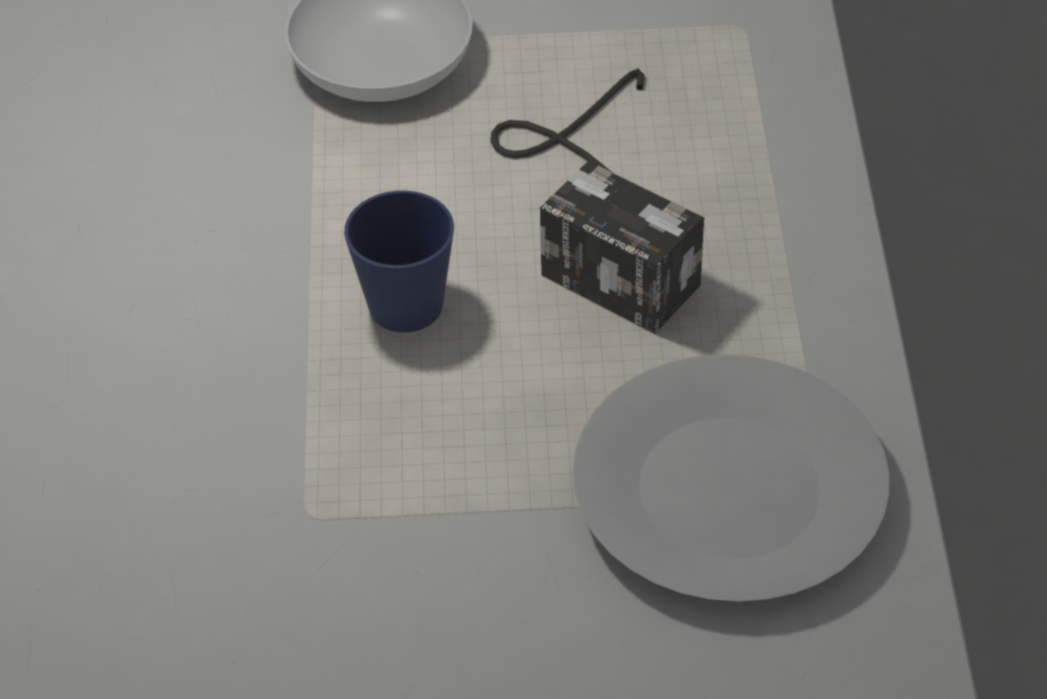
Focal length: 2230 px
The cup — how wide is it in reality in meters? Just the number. 0.08
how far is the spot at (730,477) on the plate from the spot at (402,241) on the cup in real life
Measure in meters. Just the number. 0.34
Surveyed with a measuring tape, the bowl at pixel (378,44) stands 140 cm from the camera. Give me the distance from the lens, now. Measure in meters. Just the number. 1.4
